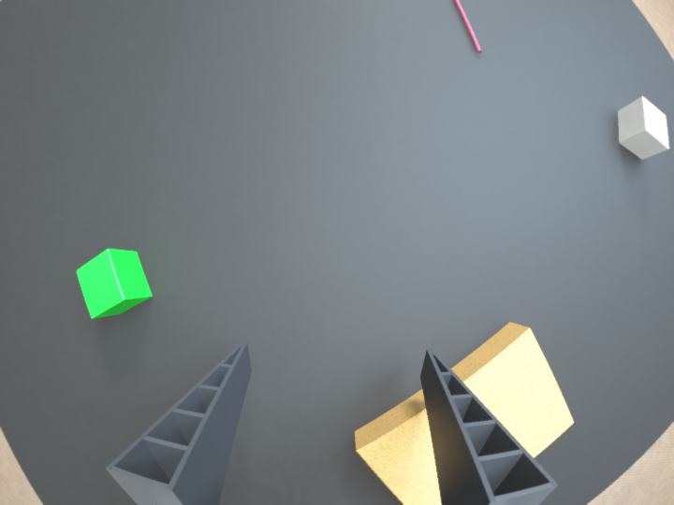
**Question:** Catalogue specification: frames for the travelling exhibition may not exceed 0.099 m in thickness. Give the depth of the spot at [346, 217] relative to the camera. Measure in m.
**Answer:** 0.167 m

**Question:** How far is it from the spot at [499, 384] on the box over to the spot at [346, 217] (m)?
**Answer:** 0.117 m

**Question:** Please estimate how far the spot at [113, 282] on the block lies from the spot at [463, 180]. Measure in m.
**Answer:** 0.194 m

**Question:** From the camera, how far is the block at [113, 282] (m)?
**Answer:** 0.138 m

